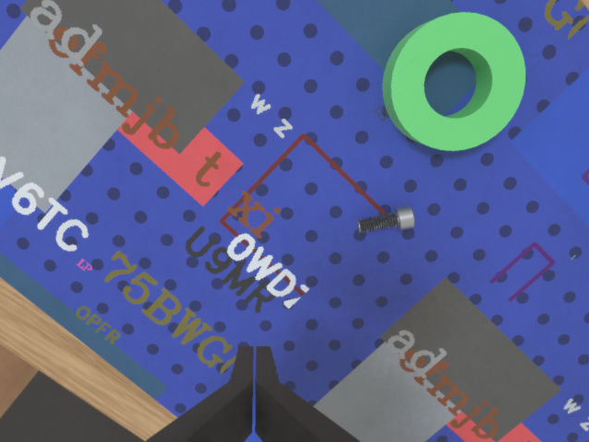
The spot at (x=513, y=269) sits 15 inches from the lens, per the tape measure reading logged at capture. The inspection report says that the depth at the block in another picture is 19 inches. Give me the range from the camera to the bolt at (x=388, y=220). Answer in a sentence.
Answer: It's 14 inches away.
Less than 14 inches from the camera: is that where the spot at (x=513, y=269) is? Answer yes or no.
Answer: No.
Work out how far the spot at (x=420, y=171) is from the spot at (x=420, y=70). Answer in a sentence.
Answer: I get 3 inches.
